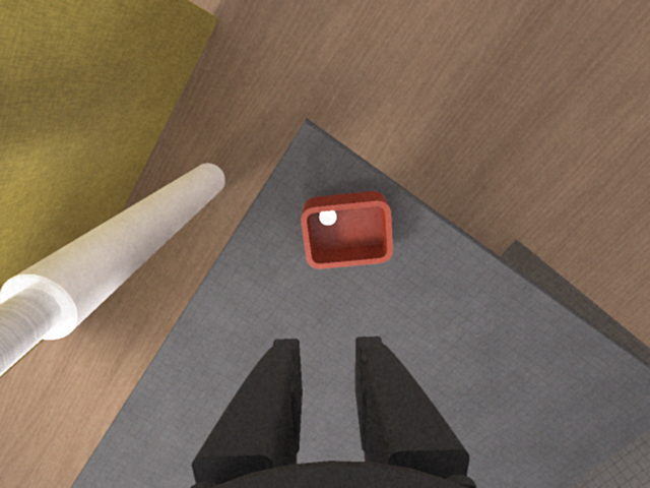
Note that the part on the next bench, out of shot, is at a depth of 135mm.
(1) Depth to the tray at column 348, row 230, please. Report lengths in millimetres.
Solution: approx. 429mm
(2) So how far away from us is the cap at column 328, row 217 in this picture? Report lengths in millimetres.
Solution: approx. 398mm
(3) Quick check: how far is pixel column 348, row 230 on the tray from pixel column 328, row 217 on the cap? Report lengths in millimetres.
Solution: approx. 40mm
